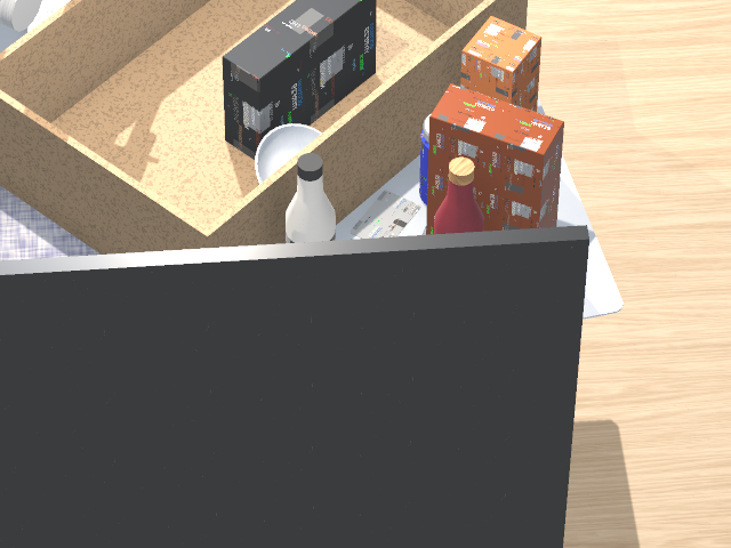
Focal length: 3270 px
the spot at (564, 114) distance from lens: 5.31 m
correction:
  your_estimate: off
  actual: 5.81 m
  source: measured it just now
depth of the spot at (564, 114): 5.81 m
